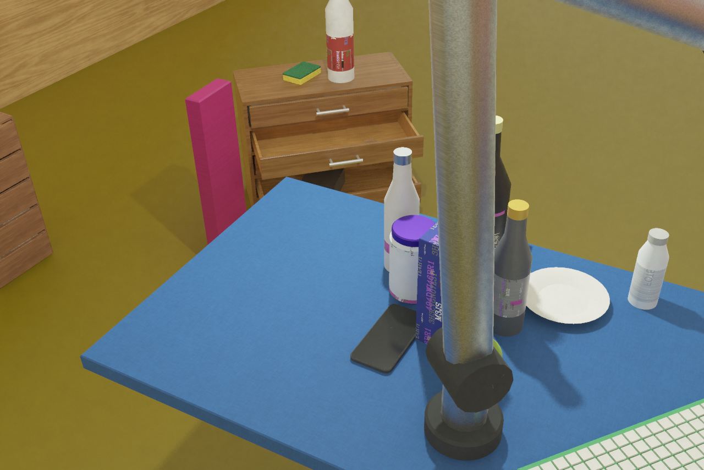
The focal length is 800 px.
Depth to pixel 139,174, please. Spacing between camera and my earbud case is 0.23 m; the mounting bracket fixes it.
About 3.064 m
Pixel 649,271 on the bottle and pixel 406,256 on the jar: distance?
About 0.389 m
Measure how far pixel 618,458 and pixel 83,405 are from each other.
About 1.498 m
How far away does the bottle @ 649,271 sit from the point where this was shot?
About 1.273 m
